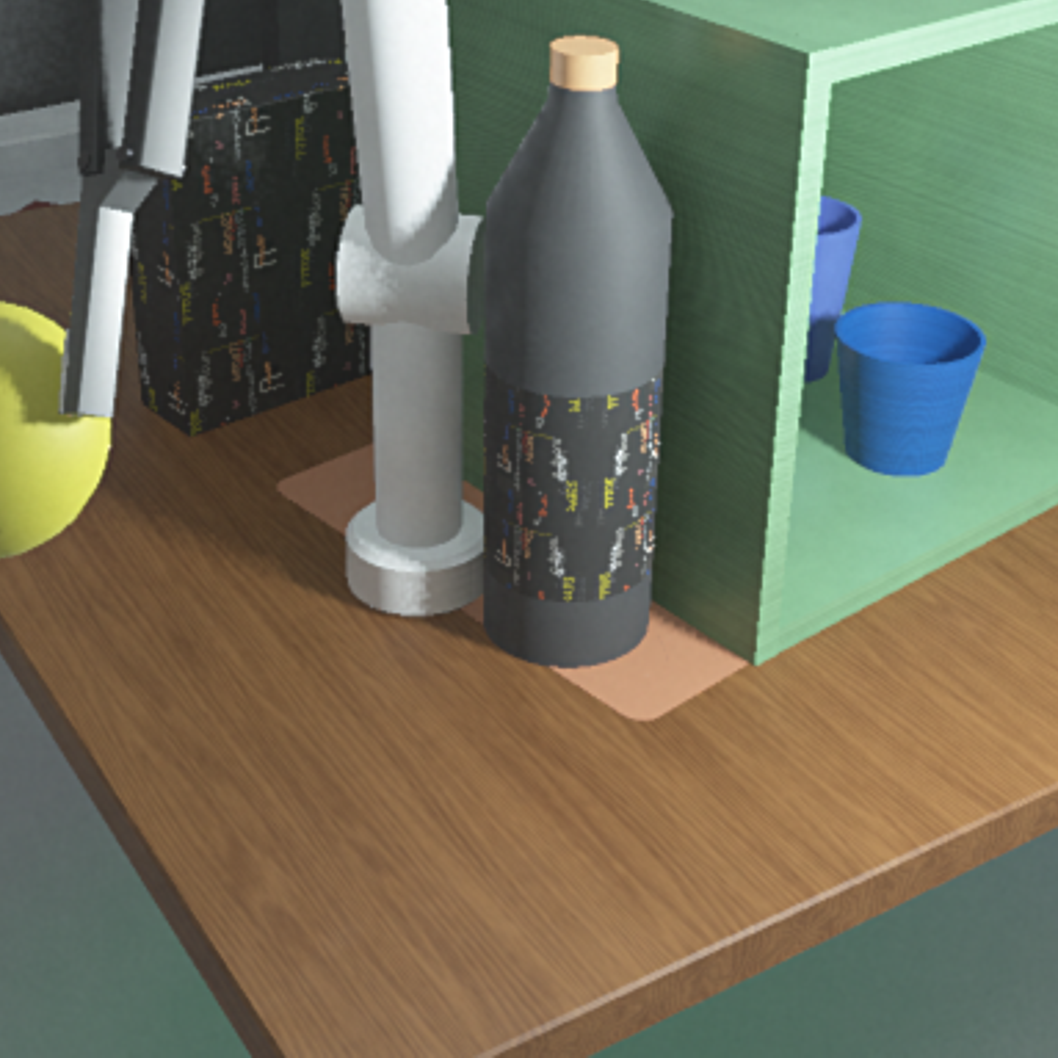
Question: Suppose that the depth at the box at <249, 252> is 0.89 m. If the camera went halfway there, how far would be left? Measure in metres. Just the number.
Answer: 0.445

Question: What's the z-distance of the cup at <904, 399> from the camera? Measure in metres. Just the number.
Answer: 0.844

